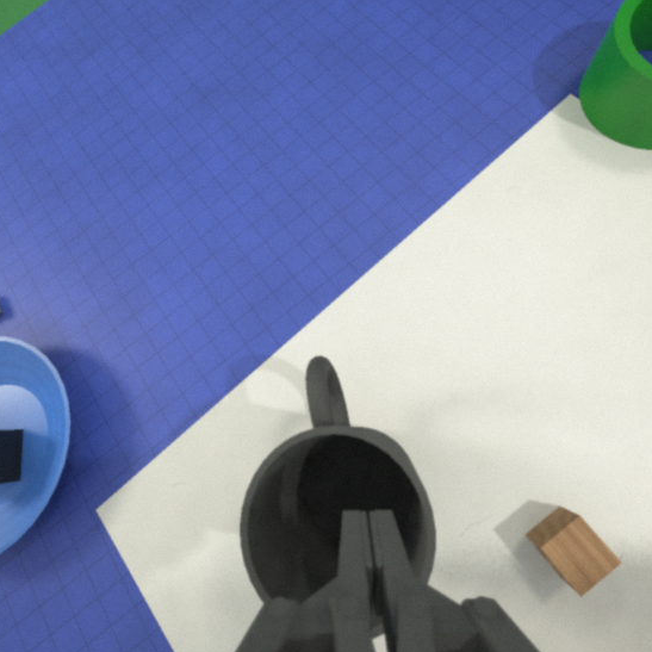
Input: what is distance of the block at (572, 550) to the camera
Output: It's about 19.5 centimeters away.
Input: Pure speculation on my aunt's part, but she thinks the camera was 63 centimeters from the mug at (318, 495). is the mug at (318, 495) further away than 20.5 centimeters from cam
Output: Yes.
